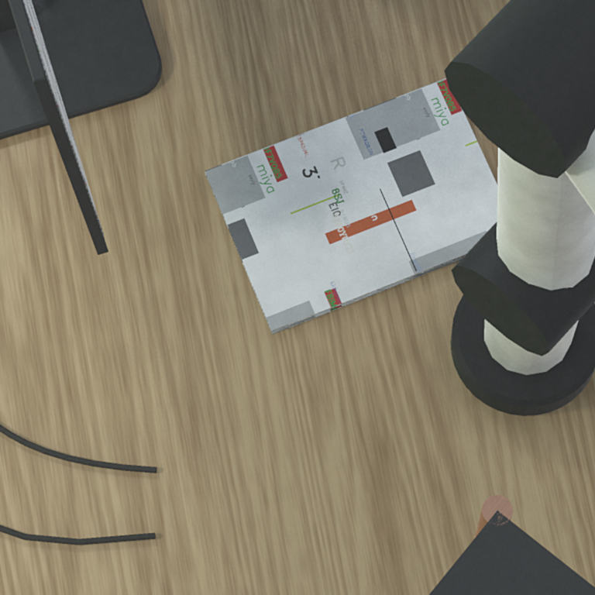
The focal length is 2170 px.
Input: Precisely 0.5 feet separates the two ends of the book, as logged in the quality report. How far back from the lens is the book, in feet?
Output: roughly 4.1 feet
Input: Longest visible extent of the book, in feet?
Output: 0.5 feet
